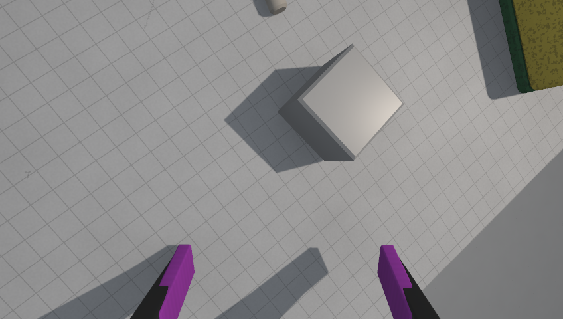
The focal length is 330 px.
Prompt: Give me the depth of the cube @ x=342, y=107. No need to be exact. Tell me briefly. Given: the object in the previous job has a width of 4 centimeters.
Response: The camera is 12 centimeters from the cube @ x=342, y=107.

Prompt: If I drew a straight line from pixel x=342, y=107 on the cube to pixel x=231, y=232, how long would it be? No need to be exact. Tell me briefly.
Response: Around 7 centimeters, point to point.

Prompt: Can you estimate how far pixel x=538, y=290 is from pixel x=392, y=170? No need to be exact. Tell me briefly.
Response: Roughly 140 centimeters in a straight line.

